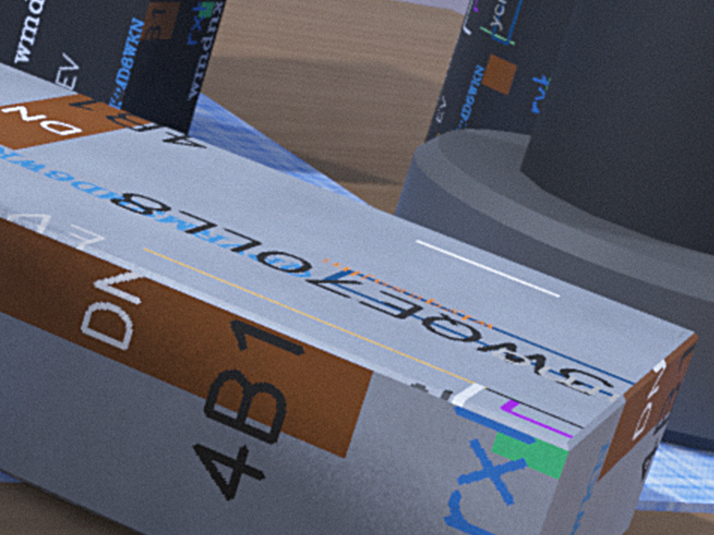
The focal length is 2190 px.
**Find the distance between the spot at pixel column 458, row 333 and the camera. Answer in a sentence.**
Measured from the camera, the spot at pixel column 458, row 333 is 12.8 in away.

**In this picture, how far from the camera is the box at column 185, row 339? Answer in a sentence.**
The box at column 185, row 339 has a depth from the camera of 12.1 in.

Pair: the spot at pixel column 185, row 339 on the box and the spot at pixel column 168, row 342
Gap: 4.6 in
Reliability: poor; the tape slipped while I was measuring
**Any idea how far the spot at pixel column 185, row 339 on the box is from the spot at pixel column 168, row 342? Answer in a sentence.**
The distance from the spot at pixel column 185, row 339 on the box to the spot at pixel column 168, row 342 is 0.1 in.

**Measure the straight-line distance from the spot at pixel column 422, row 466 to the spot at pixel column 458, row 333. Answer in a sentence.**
In the real scene, the spot at pixel column 422, row 466 and the spot at pixel column 458, row 333 are separated by 1.3 in, point to point.

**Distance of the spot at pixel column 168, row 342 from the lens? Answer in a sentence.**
The distance from the camera to the spot at pixel column 168, row 342 is 12.1 in.

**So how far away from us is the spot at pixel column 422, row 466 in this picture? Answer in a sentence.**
The camera depth at the spot at pixel column 422, row 466 is 11.7 in.

